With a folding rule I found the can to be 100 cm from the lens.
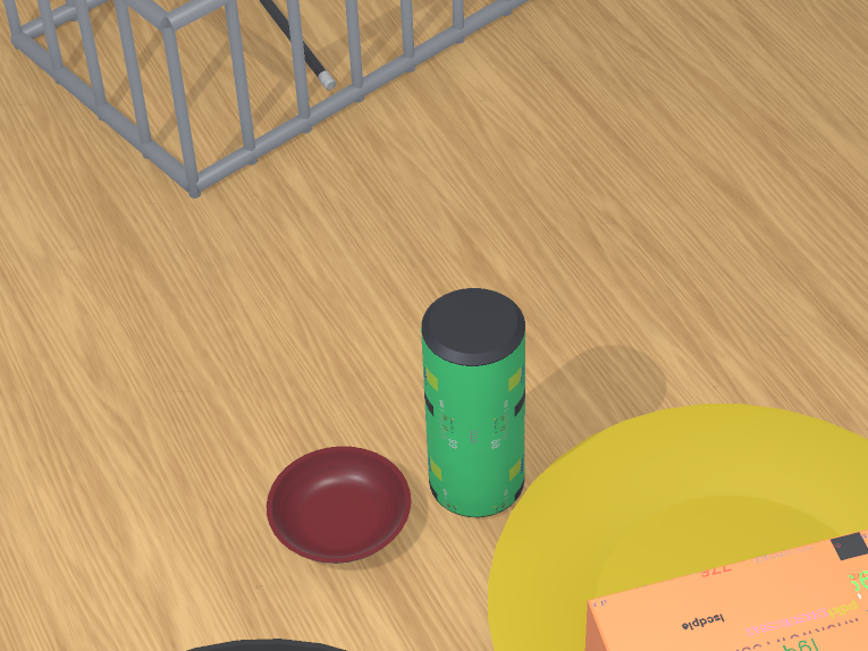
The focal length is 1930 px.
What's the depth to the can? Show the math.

Depth = 100.0 cm (from the question)
There's nothing to calculate: the depth is 100.0 cm.
